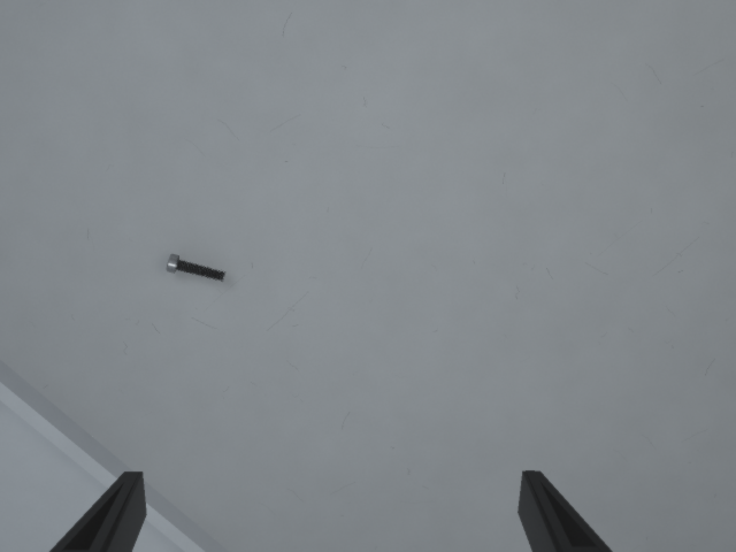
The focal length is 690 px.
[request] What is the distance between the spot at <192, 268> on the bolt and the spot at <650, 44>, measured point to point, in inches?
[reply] 9.7 inches.
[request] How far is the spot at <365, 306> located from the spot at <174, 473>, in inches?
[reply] 5.6 inches.
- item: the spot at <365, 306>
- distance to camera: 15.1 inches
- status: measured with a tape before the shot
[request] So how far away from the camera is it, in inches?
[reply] 15.1 inches.
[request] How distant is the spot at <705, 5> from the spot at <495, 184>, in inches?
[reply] 5.3 inches.
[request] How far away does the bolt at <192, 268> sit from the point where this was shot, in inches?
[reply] 14.2 inches.
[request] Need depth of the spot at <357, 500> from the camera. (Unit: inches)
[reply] 16.7 inches.
